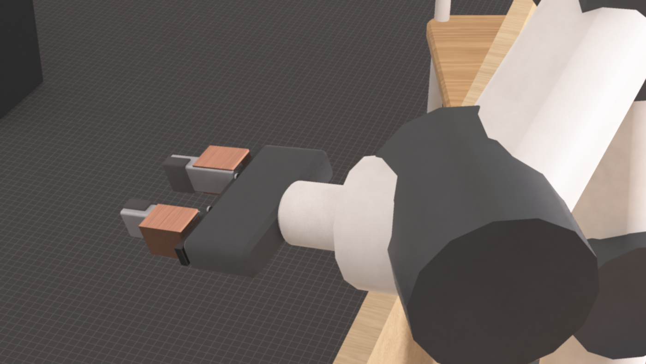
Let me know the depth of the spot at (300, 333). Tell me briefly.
The spot at (300, 333) is at a depth of 84.7 inches.
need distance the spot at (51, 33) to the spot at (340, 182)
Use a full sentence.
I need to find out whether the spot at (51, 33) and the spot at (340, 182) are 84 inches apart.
The direct distance between the spot at (51, 33) and the spot at (340, 182) works out to 40.4 inches.
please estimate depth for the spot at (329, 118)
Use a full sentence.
The camera is separated from the spot at (329, 118) by 109.7 inches.
